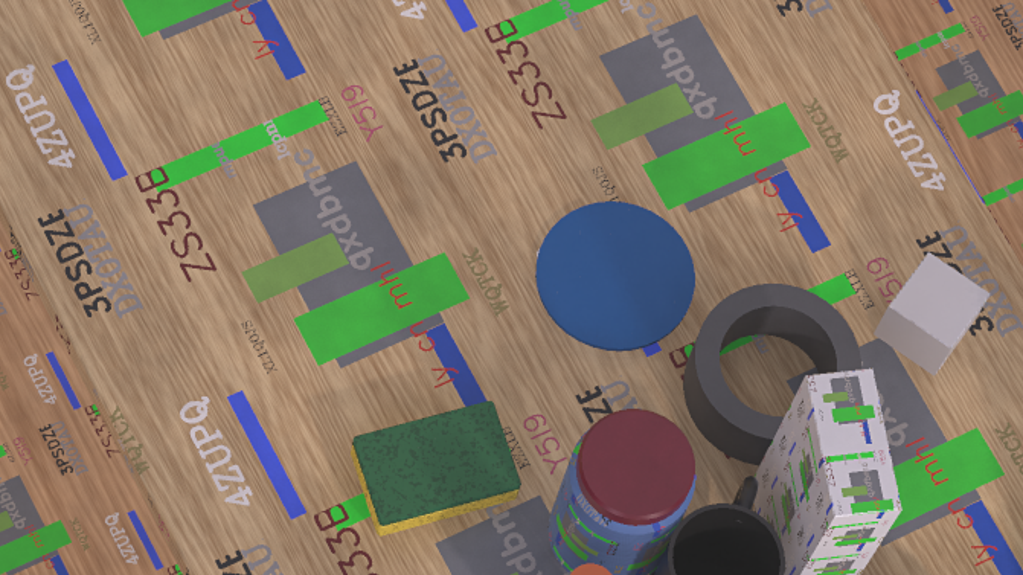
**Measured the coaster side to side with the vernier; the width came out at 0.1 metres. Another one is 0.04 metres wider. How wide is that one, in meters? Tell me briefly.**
That comes to 0.14 metres.

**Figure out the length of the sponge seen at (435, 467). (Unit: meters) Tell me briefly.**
It's 0.09 metres long.

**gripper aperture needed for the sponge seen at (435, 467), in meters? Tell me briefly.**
0.06 metres

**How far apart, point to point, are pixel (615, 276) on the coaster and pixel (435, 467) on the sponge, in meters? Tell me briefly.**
It comes to 0.18 metres.

